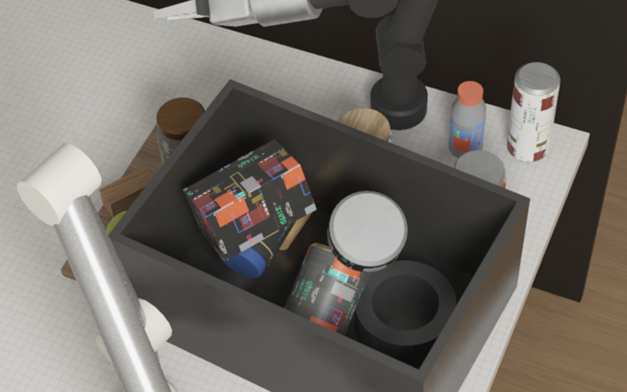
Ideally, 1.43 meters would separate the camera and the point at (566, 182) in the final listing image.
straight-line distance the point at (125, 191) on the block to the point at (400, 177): 0.35 meters.
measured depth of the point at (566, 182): 1.79 meters.
